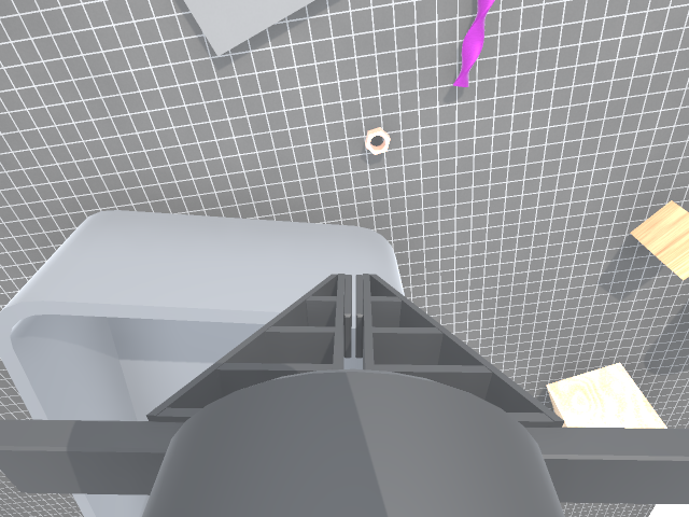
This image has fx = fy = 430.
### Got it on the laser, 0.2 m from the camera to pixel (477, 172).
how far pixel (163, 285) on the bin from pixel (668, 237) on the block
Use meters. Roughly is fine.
Straight line: 0.23 m.

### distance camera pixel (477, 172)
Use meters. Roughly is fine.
That's given as 0.2 m.

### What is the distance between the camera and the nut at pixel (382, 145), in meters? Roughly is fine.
It's 0.19 m away.

